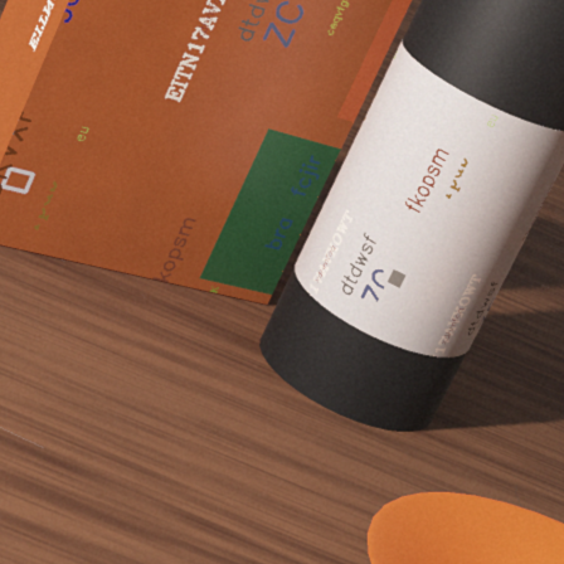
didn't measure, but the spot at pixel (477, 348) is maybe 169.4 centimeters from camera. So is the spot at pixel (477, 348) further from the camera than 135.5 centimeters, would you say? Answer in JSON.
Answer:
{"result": false}
